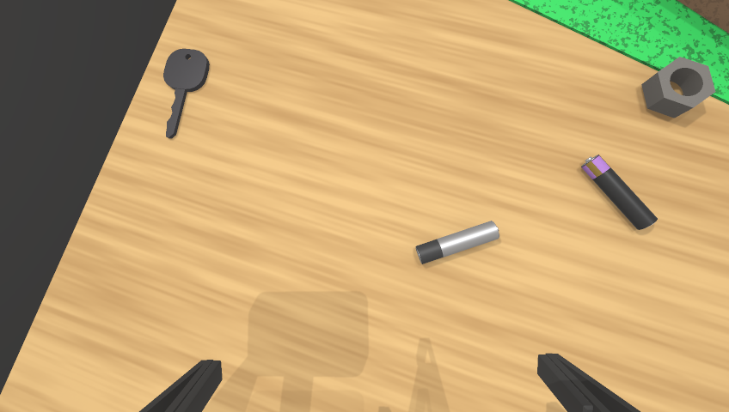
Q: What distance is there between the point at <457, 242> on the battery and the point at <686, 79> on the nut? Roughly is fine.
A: 16 centimetres
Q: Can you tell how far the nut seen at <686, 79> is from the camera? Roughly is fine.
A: 20 centimetres
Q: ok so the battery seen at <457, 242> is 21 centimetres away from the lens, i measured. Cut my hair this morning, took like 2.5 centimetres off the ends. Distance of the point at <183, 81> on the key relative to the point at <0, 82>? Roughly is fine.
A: 17 centimetres
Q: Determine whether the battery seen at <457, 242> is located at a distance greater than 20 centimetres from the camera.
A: yes
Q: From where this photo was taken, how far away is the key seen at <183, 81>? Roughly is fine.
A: 25 centimetres
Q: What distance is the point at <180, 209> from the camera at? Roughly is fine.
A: 24 centimetres
